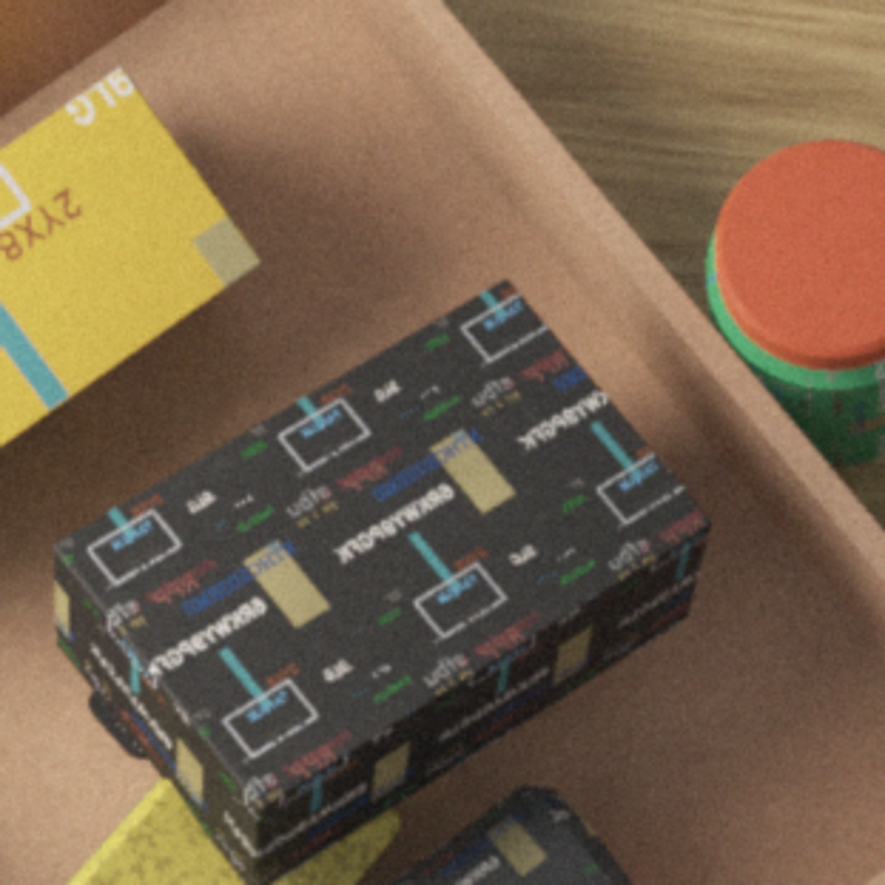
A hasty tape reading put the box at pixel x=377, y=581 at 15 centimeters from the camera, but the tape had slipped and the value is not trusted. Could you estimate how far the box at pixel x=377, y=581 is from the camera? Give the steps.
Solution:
Actual size ≈ 16.7 cm
Edge pixels: (130, 735), (623, 419)
Size in pixels = √((623 − 130)² + (735 − 419)²) = 586 px
Focal length ≈ 4260 px
Depth = focal length × actual size ÷ size in pixels = 4260 × 16.7 ÷ 586 = 121.4 cm
